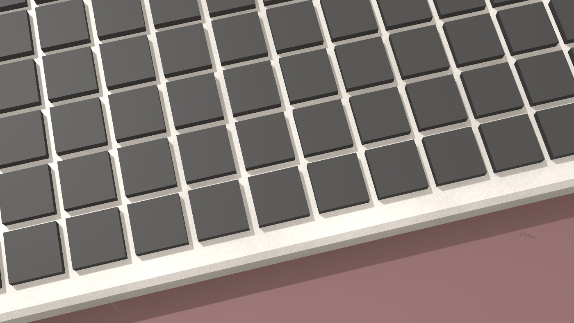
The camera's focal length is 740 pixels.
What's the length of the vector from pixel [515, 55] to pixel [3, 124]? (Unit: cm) About 16.9cm
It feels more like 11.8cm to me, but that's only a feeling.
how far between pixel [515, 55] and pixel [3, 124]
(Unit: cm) About 16.9cm
